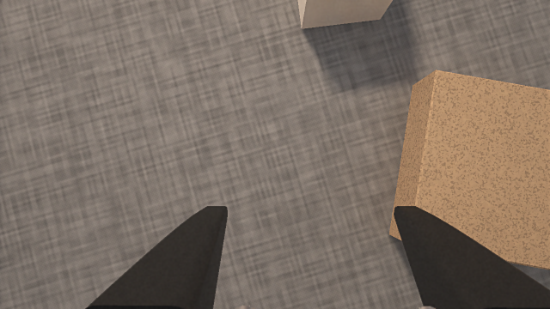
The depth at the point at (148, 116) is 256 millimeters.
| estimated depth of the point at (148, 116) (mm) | 256 |
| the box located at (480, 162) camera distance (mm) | 214 |
